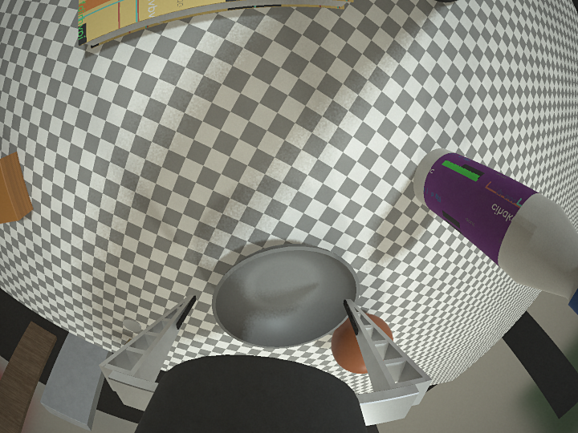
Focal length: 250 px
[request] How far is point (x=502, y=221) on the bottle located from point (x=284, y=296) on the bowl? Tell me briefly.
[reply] They're about 18.3cm apart.
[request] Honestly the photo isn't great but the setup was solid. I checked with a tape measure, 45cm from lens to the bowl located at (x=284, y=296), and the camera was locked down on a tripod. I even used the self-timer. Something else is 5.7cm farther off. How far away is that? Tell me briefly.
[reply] That comes to 50.7cm.
